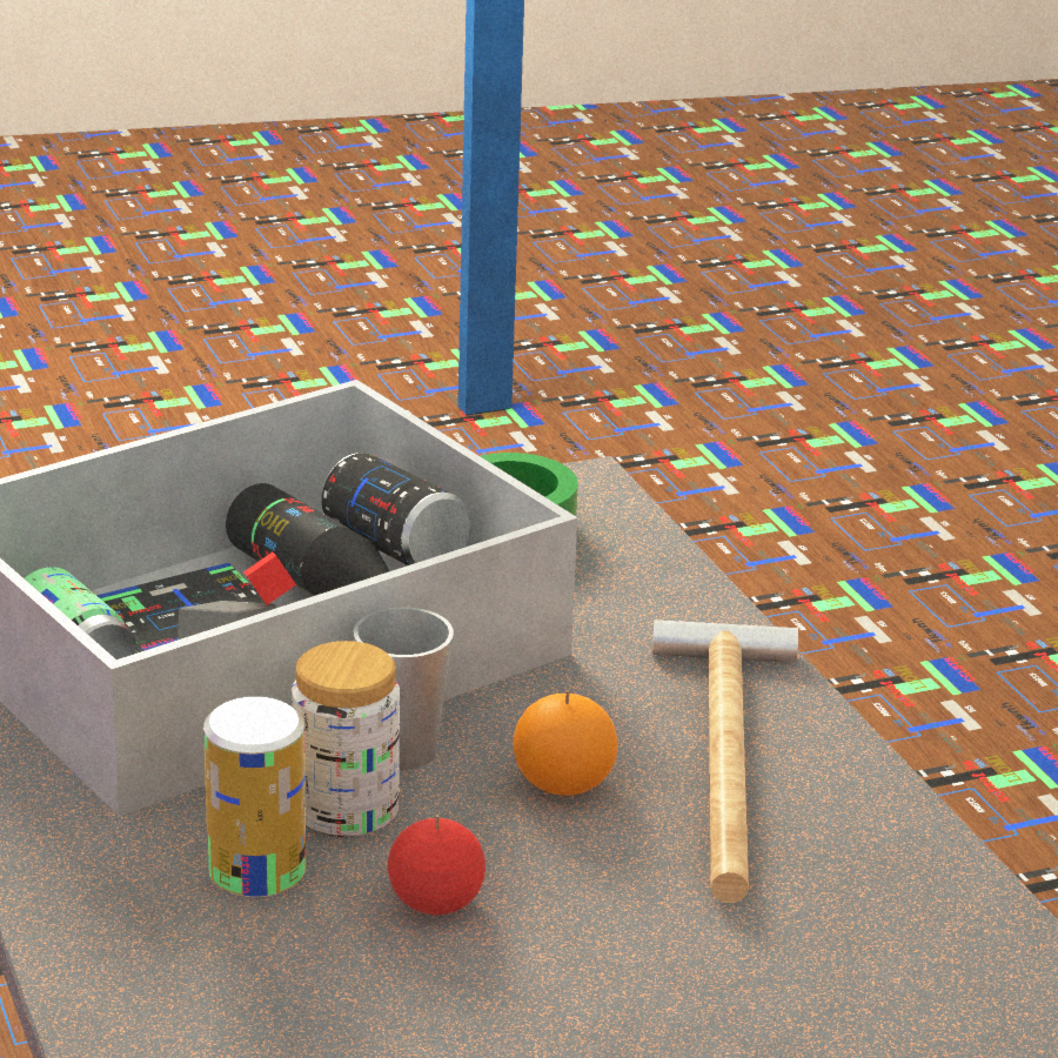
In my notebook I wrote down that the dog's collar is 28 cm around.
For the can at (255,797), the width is 6 cm.
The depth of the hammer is 187 cm.
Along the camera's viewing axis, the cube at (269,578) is 197 cm out.
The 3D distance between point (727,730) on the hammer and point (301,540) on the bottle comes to 38 cm.
